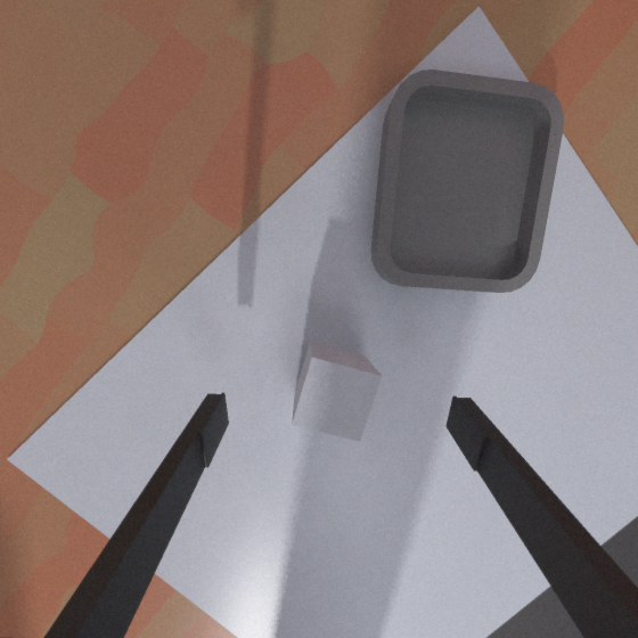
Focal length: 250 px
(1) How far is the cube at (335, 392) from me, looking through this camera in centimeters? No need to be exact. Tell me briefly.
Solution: 12 cm or so.
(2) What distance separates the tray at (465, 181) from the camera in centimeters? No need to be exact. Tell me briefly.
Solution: About 14 cm from the camera.
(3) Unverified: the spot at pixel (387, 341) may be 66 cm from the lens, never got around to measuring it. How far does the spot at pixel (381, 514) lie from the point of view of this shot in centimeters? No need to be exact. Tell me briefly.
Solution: 17 cm from the camera.
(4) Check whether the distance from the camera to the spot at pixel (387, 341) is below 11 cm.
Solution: no
